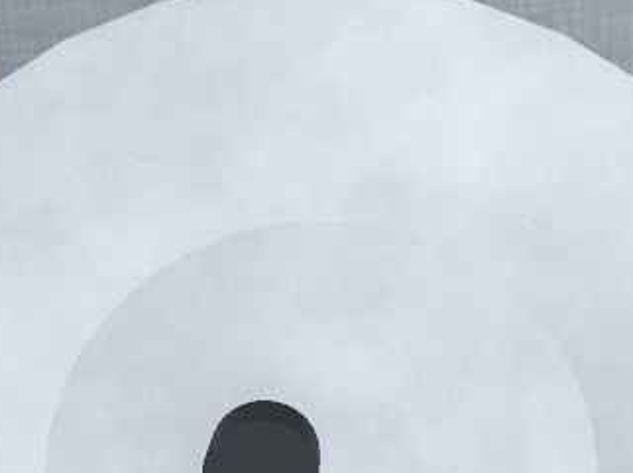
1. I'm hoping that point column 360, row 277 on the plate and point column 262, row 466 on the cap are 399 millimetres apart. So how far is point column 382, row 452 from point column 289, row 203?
approximately 70 millimetres
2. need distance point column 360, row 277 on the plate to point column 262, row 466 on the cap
approximately 53 millimetres
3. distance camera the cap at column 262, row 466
approximately 210 millimetres
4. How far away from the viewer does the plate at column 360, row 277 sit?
approximately 218 millimetres
